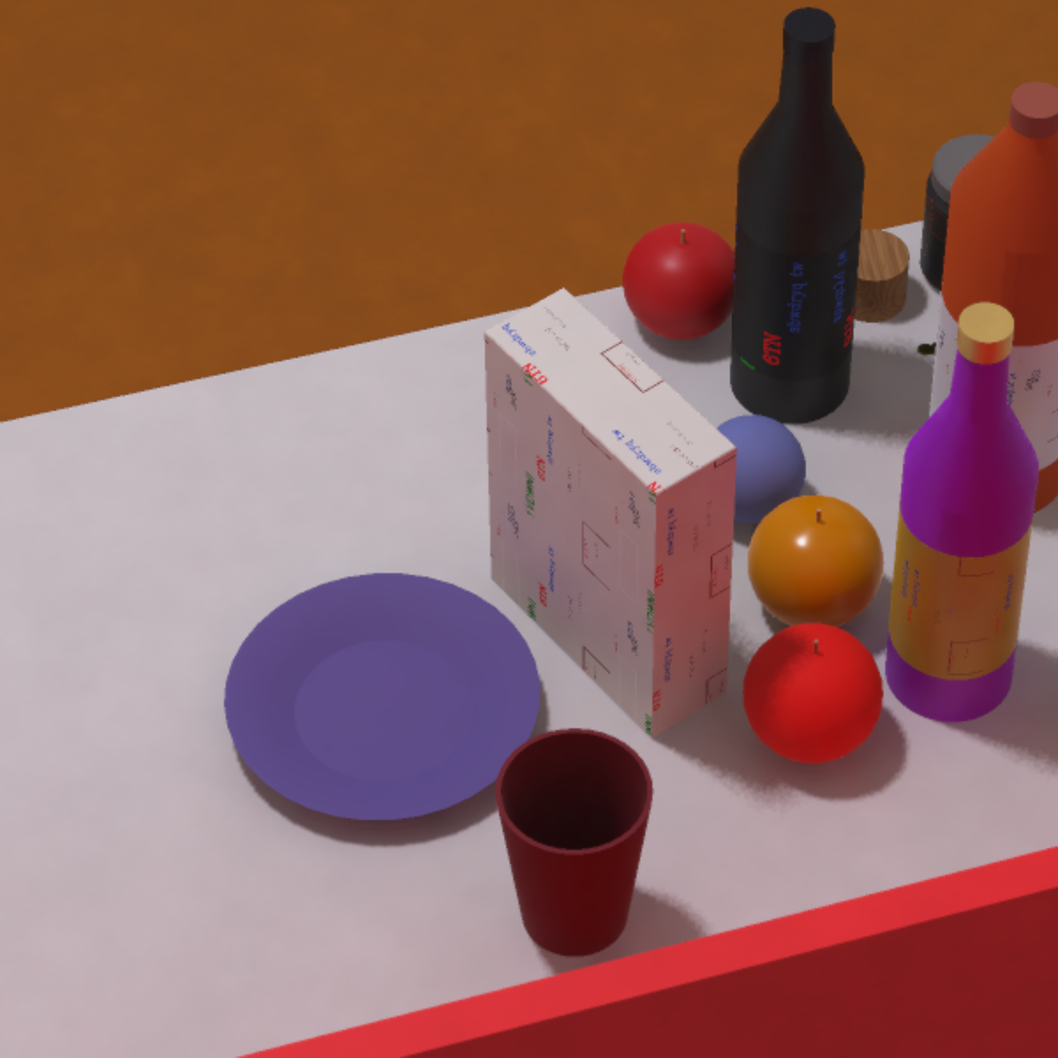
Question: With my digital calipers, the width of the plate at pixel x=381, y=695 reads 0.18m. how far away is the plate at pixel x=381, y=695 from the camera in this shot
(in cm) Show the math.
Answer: Physical size ≈ 18.0 cm (your figure)
Endpoints: (224, 696), (538, 696)
Apparent size = 538 - 224 = 314 px
Focal length ≈ 4030 px
Distance = focal length * physical size / apparent size = 4030 * 18.0 / 314 = 231.0 cm
